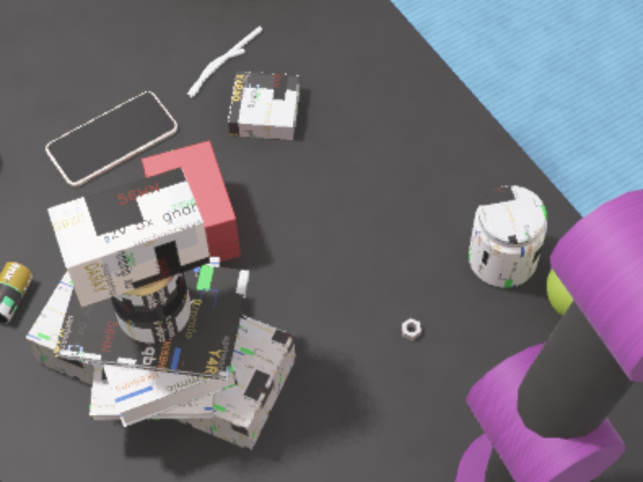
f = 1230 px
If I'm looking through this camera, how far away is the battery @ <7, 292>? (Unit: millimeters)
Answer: 1371 mm
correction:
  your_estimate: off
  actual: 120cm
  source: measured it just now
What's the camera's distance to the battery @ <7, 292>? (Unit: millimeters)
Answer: 1200 mm
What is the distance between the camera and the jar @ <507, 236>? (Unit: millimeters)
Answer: 1152 mm
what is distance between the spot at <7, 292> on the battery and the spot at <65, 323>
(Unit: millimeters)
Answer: 133 mm
